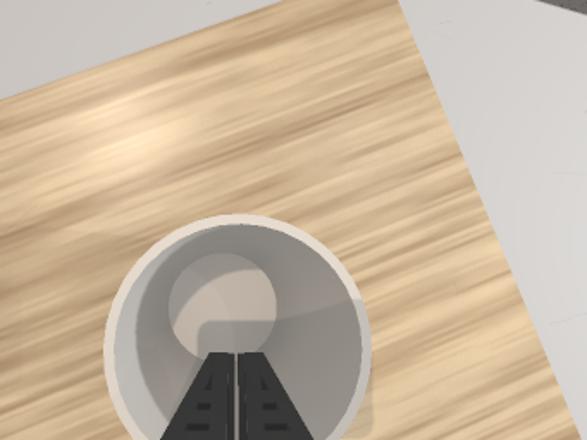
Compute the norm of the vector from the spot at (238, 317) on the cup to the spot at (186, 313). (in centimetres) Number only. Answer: 2.4
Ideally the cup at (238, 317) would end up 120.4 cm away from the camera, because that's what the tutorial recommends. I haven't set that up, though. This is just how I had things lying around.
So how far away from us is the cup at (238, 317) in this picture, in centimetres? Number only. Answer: 23.6
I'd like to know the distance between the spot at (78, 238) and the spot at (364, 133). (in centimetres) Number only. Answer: 14.5
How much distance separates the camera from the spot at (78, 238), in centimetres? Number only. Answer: 22.6
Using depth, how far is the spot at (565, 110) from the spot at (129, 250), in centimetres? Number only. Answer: 22.6
